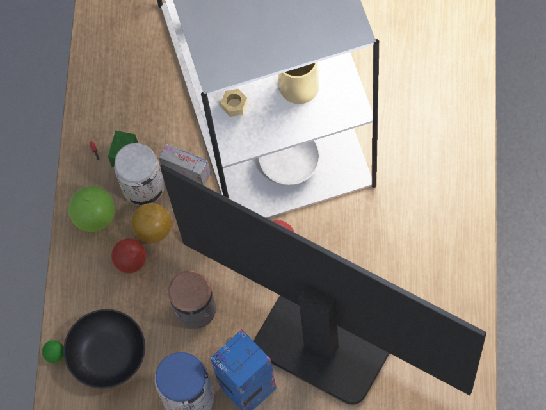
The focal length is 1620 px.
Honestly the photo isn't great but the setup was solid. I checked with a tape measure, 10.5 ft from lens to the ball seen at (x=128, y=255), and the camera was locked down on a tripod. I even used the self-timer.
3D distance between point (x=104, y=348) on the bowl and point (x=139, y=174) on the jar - 1.1 ft
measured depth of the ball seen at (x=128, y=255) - 10.5 ft
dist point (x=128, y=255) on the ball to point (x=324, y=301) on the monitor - 1.6 ft
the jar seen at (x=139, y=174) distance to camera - 10.5 ft
